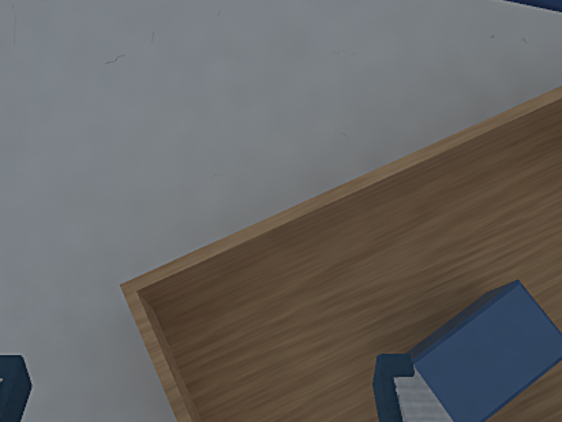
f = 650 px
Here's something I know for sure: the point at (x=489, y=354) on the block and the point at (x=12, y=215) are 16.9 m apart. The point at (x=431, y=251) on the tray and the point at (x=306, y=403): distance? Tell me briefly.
7 centimetres
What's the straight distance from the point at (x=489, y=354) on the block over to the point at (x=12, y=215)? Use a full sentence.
Roughly 16.9 centimetres. The 16.9 m figure must have the wrong number or unit.
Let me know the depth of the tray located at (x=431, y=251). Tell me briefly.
It's roughly 23.8 centimetres from the lens.
